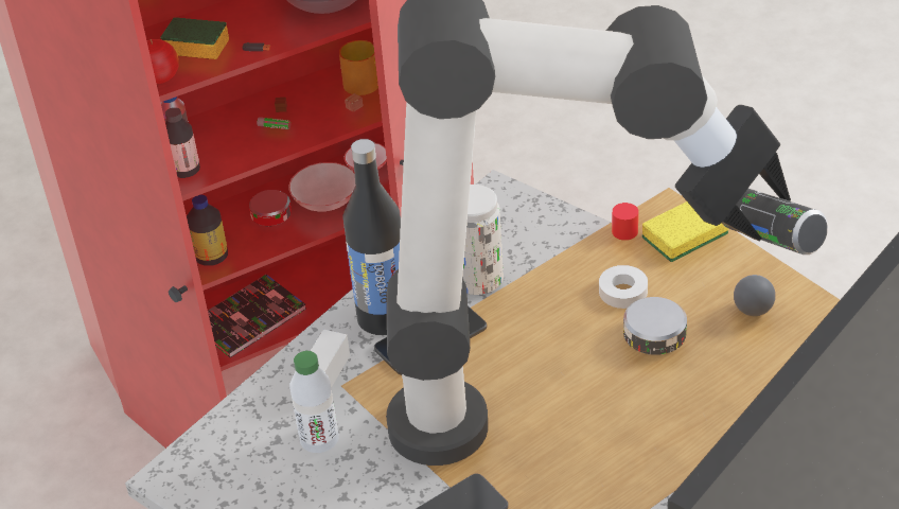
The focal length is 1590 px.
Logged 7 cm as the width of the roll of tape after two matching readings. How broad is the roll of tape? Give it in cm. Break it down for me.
Physical size ≈ 7.0 cm (as stated)
So the width is 7.0 cm.
